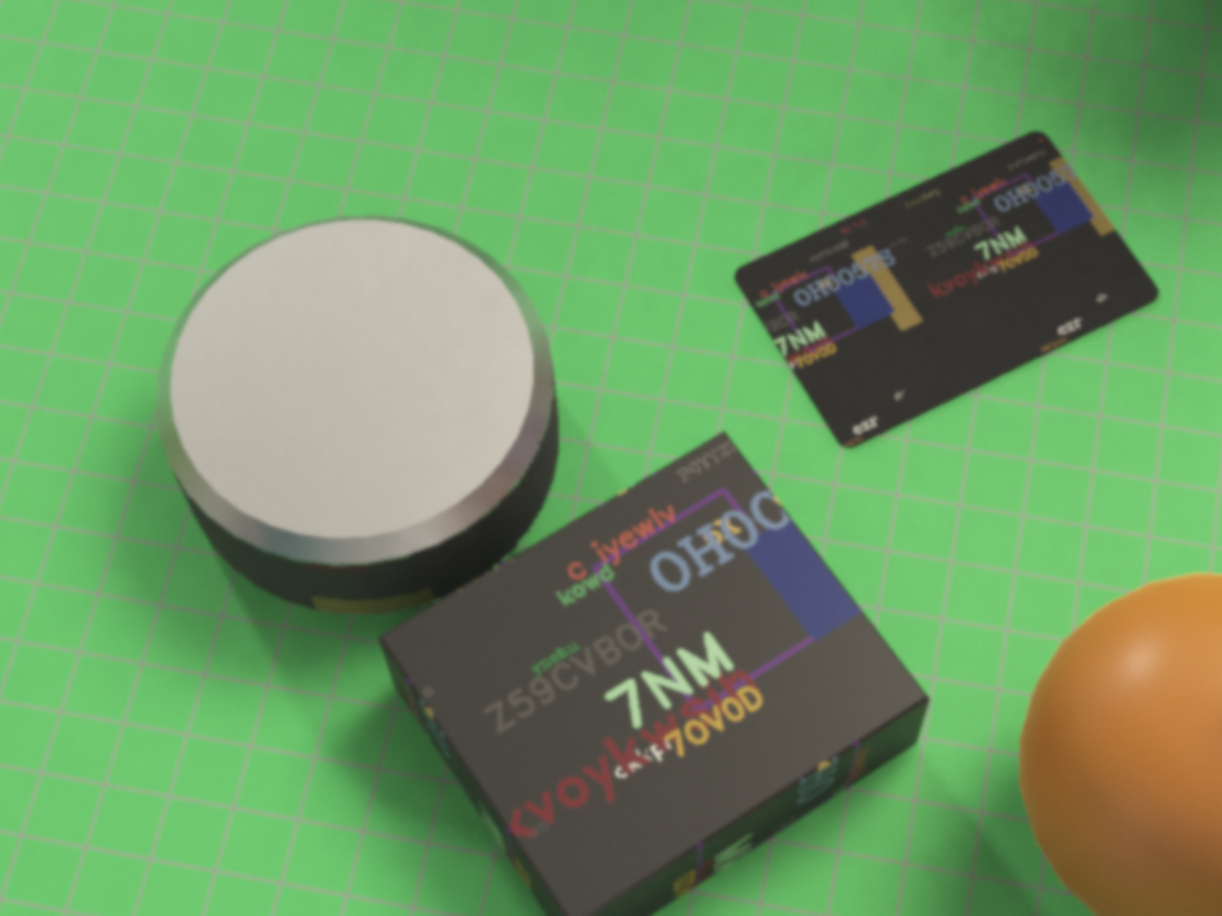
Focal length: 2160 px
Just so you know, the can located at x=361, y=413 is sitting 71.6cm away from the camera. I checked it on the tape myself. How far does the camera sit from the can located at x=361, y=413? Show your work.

Depth = 71.6 cm (from the question)
Answer: 71.6 cm
